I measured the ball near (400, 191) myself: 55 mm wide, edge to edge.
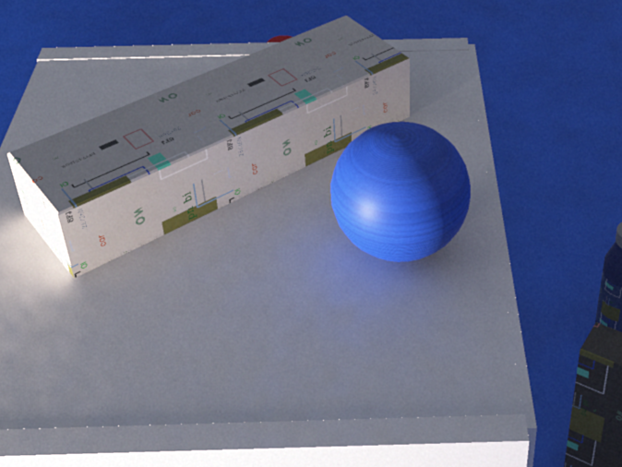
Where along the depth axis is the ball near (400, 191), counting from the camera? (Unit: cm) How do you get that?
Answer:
Physical size ≈ 5.5 cm (your figure)
Edges: (331, 191), (470, 191)
Size in pixels = 470 - 331 = 139 px
Focal length ≈ 1070 px
Distance from the camera = focal length × physical size / size in pixels = 1070 × 5.5 / 139 = 42.3 cm
